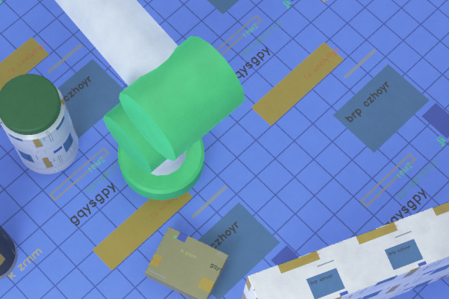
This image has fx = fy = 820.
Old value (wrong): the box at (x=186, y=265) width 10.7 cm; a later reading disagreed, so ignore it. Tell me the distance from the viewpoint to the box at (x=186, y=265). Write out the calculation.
Physical size ≈ 8.8 cm
Opposite edges: (157, 250), (217, 280)
Size in pixels = sqrt((217 - 157)^2 + (280 - 250)^2) = 67 px
Distance = focal length * physical size / size in pixels = 820 * 8.8 / 67 = 107.7 cm
